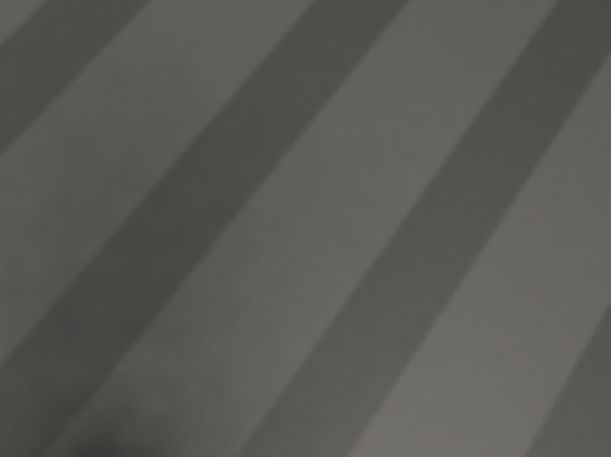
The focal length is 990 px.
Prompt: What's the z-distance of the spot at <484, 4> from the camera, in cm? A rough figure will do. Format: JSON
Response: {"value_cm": 31}

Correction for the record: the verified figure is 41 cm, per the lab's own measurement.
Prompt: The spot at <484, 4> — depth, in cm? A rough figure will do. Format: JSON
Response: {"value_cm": 41}

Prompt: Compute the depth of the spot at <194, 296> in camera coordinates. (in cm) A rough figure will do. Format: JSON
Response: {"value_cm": 33}

